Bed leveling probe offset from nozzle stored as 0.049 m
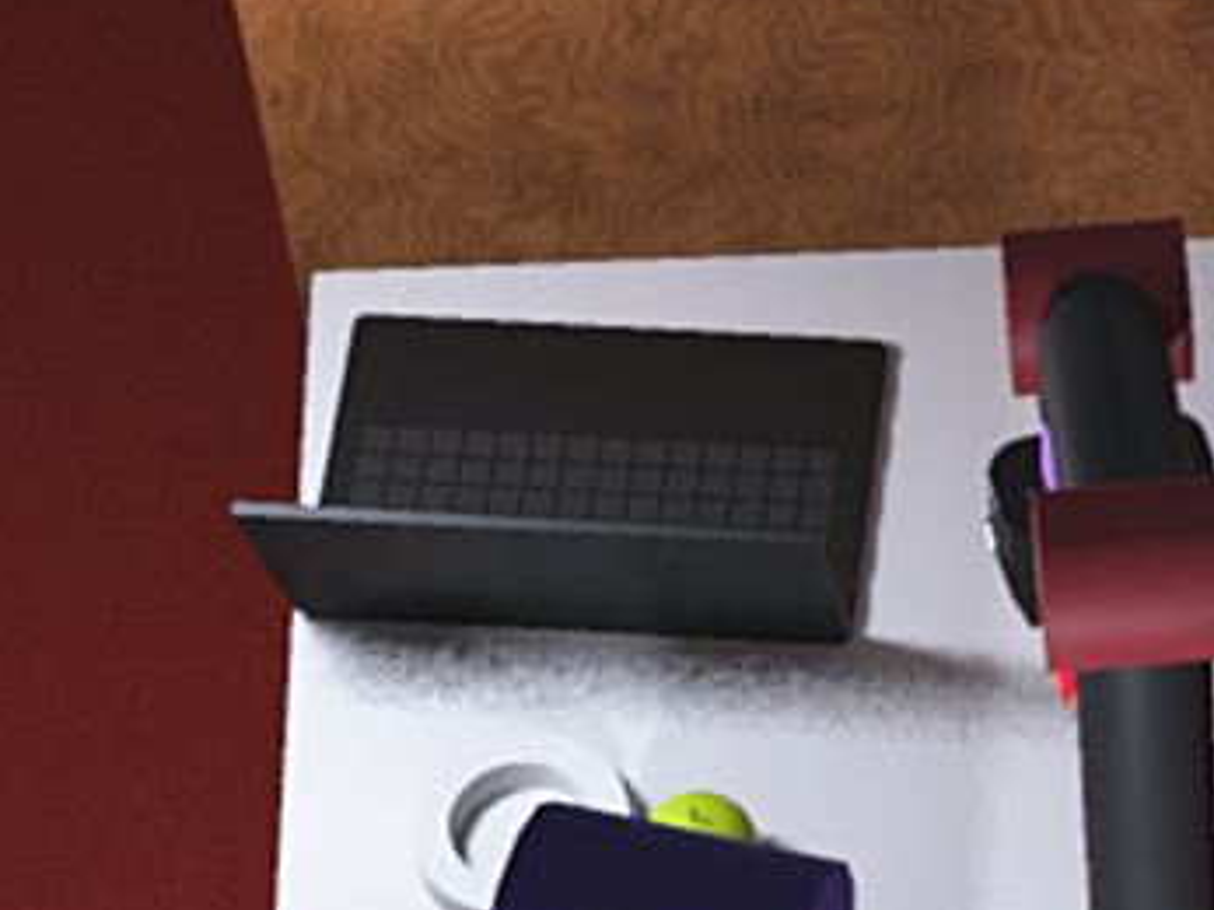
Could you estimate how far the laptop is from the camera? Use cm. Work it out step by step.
Actual span ≈ 30.1 cm
Endpoints: (325, 464), (870, 493)
Span in pixels = √((870 − 325)² + (493 − 464)²) = 546 px
Focal length ≈ 5920 px
Depth = focal length × actual span ÷ span in pixels = 5920 × 30.1 ÷ 546 = 326.4 cm
